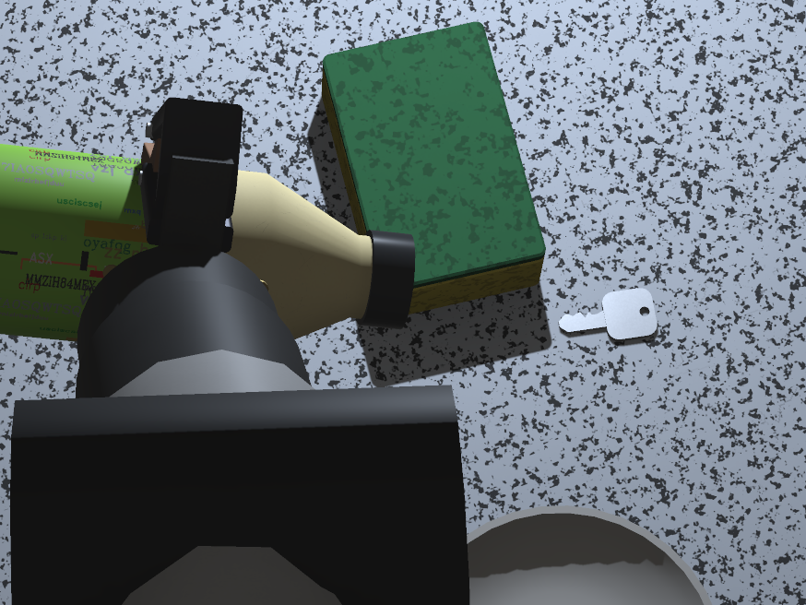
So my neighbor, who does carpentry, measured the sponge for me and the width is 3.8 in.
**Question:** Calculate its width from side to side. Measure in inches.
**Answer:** 3.8

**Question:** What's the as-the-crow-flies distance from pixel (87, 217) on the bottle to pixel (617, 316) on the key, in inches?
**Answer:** 23.4

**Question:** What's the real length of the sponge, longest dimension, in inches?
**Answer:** 5.9

